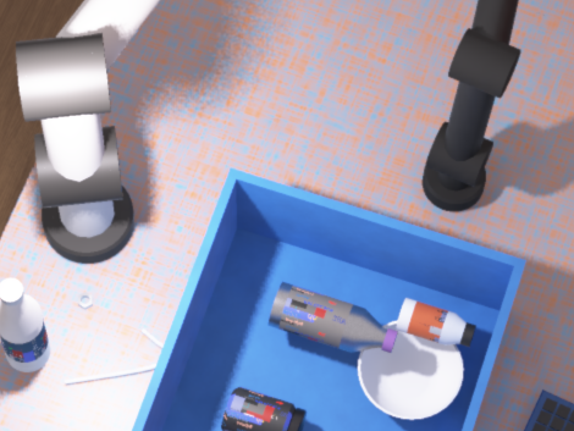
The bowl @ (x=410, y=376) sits 9 ft from the camera.
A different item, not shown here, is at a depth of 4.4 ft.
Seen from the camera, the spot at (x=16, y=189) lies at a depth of 12 ft.
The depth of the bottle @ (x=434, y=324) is 9 ft.
